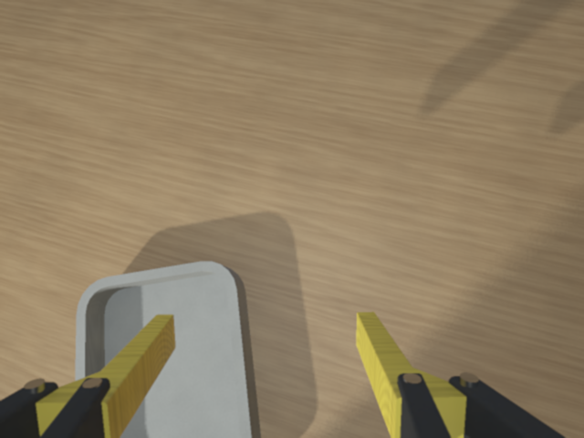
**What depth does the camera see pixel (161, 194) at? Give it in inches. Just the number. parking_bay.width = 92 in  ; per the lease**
9.9

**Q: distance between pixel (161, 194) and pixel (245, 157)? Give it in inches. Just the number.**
2.5

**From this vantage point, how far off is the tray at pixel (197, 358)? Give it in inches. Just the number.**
8.6

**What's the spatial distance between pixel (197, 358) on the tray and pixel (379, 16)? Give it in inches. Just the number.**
10.7

